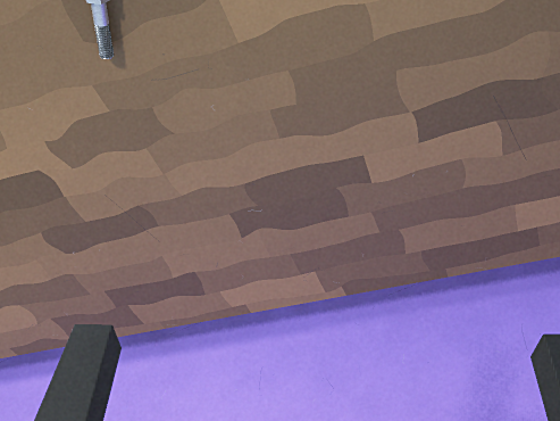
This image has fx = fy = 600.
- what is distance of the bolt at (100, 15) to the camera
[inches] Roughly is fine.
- 16 inches
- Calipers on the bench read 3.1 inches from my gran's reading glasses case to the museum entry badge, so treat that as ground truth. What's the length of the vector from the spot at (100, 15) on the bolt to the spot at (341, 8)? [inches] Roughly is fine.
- 6 inches
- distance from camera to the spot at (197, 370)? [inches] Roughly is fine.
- 29 inches
